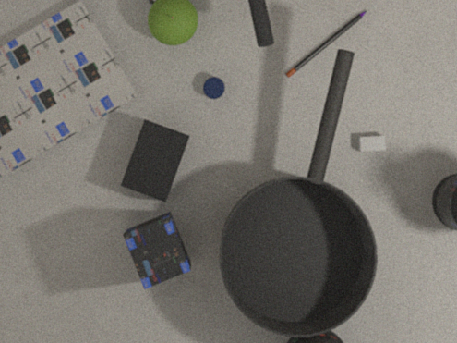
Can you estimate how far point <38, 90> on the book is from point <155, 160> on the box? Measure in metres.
0.19 m
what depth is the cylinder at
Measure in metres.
2.01 m
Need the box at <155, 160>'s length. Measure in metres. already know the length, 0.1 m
0.1 m
